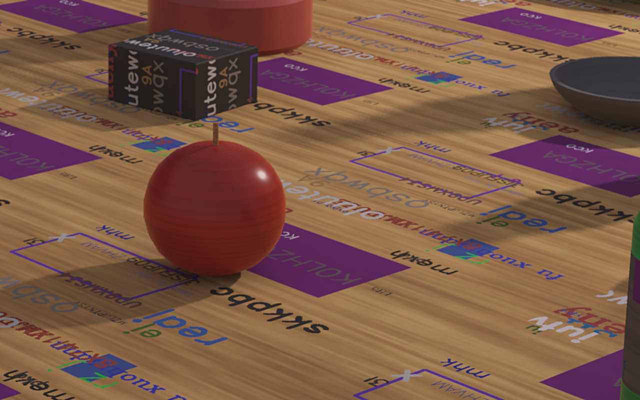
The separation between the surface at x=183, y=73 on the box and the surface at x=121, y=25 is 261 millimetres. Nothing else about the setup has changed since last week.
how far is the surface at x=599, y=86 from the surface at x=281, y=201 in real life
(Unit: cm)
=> 42.5 centimetres
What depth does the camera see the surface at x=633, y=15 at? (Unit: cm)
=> 173.7 centimetres
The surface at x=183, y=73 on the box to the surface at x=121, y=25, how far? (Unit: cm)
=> 26.1 centimetres
